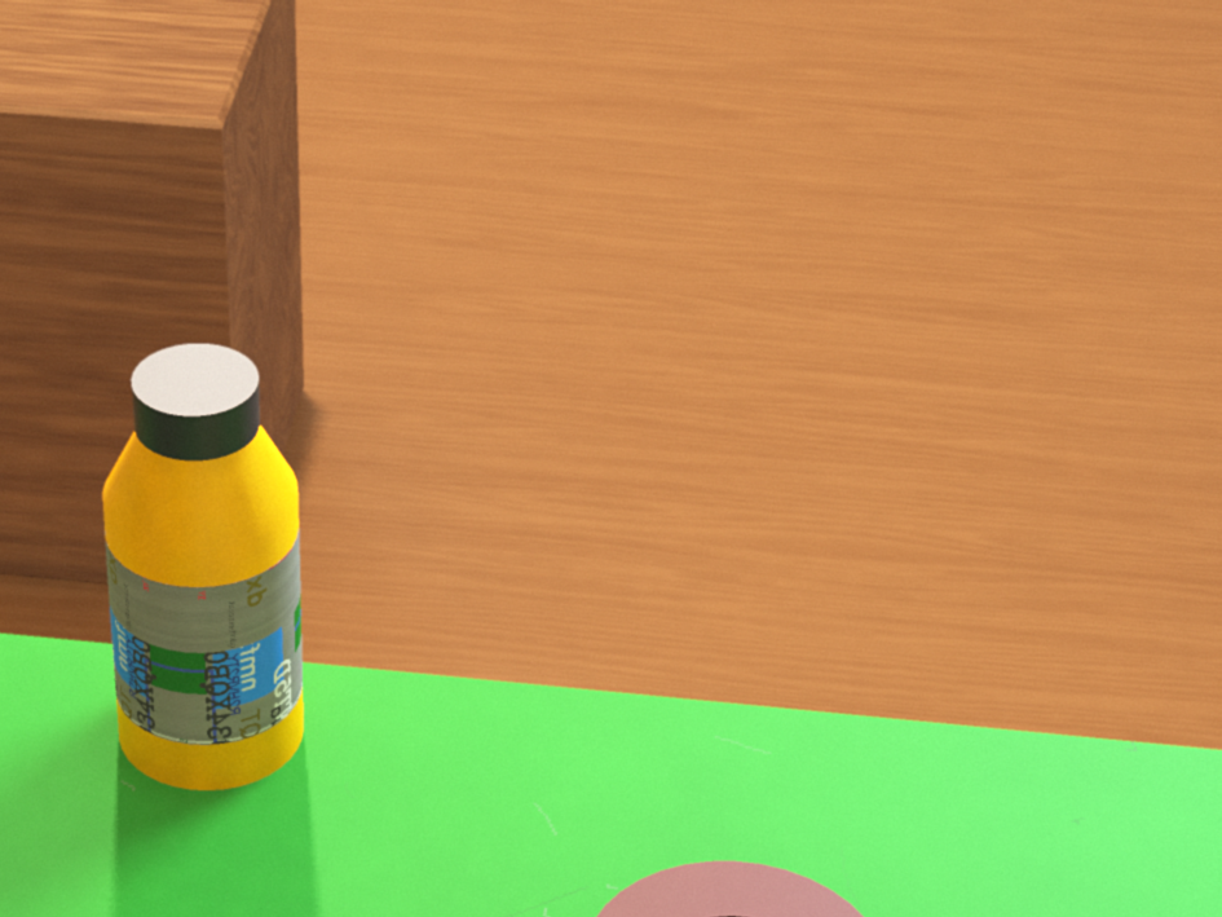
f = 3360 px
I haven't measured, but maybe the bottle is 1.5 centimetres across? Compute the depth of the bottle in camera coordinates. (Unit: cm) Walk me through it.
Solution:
Real size ≈ 4.6 cm
Opposite edges: (107, 570), (299, 563)
Size in the image = √((299 - 107)² + (570 - 563)²) = 192 px
Distance from the camera = focal length · real size / size in the image = 3360 · 4.6 / 192 = 80.5 cm
